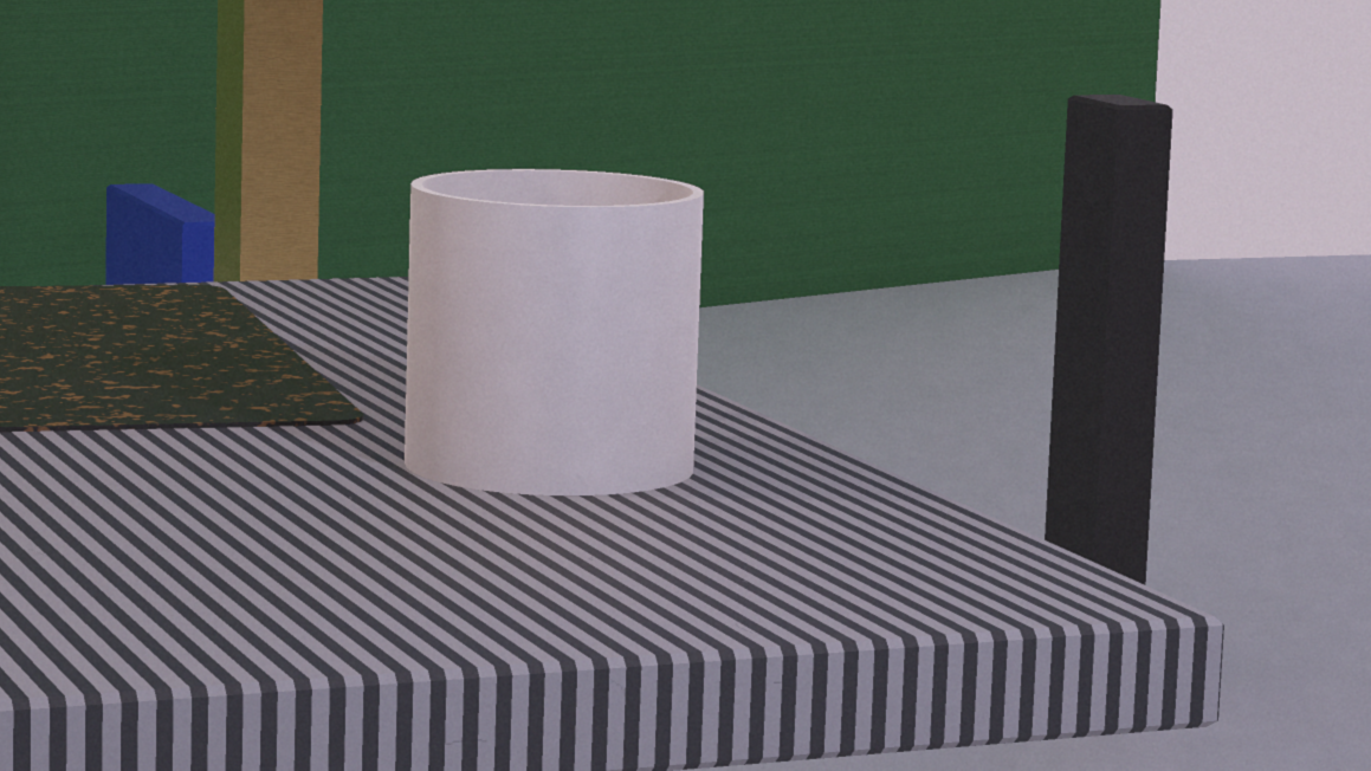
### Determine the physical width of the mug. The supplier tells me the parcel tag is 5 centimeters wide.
roughly 8 centimeters

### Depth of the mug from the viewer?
roughly 104 centimeters

